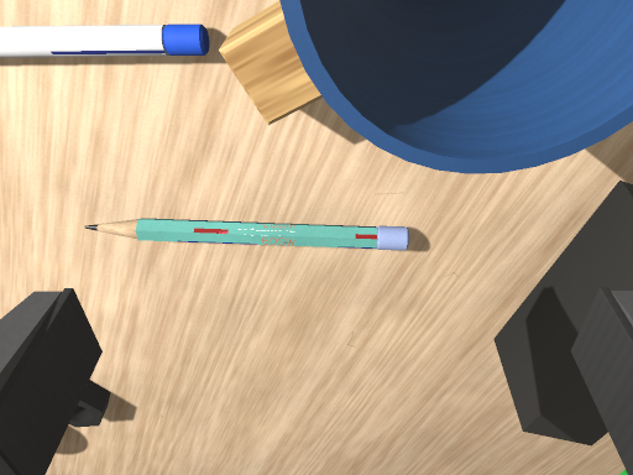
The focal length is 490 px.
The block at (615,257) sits 18.7 centimetres from the camera.
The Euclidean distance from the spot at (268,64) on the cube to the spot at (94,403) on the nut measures 22.9 centimetres.
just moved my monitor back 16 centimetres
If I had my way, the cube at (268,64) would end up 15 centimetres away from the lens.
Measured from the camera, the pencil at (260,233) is 20.9 centimetres away.
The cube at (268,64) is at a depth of 14.7 centimetres.
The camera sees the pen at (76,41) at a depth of 16.3 centimetres.
